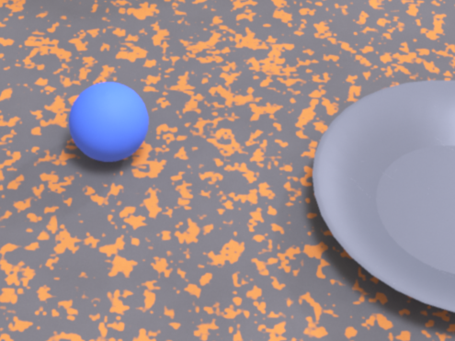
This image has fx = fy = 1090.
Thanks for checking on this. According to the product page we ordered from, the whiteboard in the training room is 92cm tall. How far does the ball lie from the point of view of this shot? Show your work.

Real size ≈ 3.8 cm
Endpoints: (69, 121), (147, 121)
Size in pixels = 147 - 69 = 78 px
Depth = focal length * real size / size in pixels = 1090 * 3.8 / 78 = 53.1 cm
